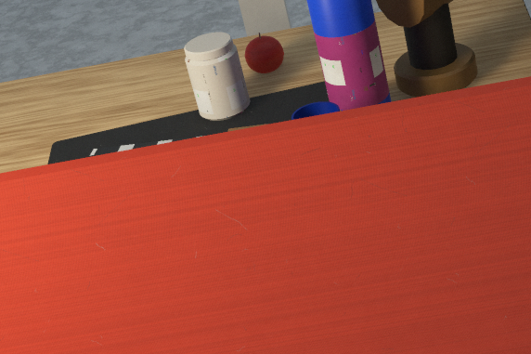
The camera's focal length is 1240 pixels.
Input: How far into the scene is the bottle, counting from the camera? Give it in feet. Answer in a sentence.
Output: It's roughly 5.5 feet from the lens.
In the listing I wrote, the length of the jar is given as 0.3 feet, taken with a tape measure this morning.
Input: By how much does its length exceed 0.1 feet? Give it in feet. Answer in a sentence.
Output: It works out to 0.2 feet.
